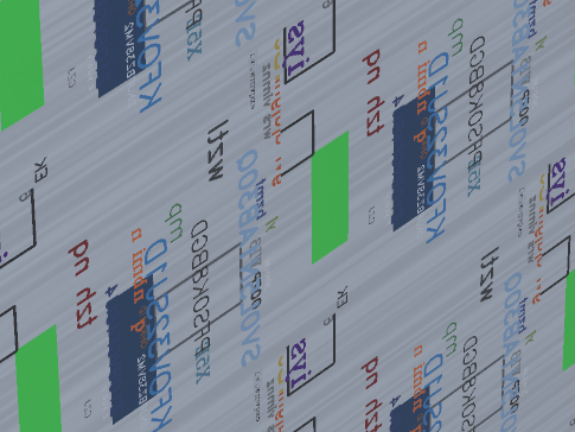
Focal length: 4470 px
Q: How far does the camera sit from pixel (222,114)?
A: Close to 594 mm.
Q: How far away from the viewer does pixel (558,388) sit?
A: Estimated at 695 mm.
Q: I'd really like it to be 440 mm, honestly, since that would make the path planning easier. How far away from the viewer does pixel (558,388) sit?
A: Depth: 695 mm.
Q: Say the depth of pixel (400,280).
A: It's about 646 mm away.
